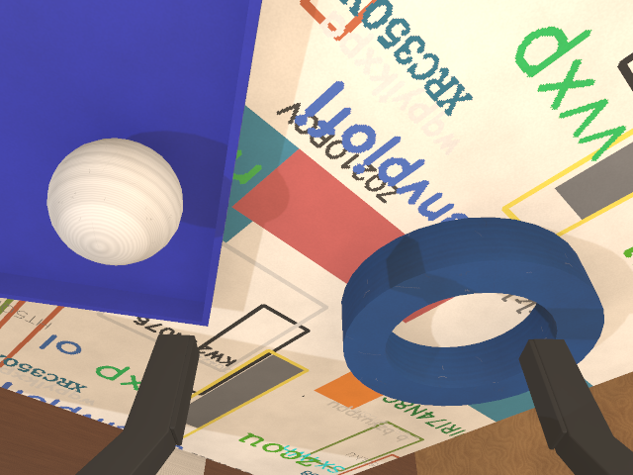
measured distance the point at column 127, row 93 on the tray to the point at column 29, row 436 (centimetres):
237
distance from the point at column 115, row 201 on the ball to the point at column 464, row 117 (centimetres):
12
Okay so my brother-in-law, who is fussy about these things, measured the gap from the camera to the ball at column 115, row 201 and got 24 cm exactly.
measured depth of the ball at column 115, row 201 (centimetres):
24
